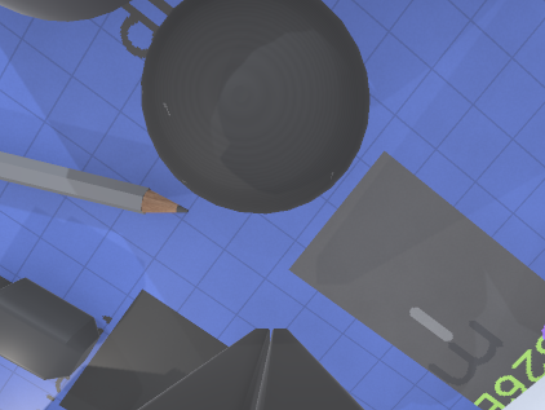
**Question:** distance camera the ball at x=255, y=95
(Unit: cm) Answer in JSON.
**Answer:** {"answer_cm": 6.8}

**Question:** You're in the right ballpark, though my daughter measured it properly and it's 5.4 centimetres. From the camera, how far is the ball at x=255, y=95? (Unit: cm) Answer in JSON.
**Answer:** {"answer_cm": 5.4}

